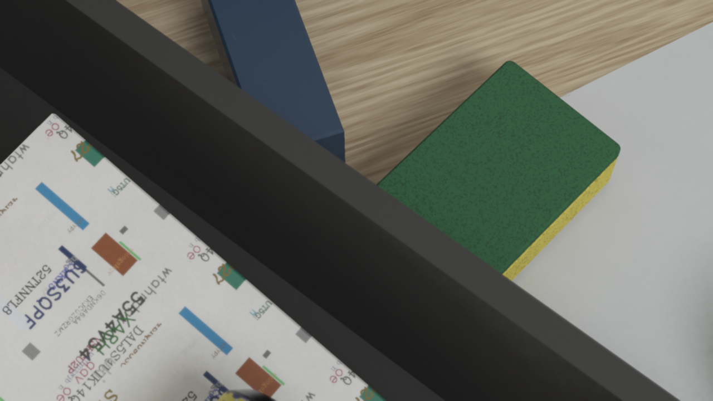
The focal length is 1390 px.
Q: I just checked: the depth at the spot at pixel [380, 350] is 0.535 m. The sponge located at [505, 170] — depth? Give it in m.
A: 0.541
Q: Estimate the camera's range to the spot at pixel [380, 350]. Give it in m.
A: 0.535
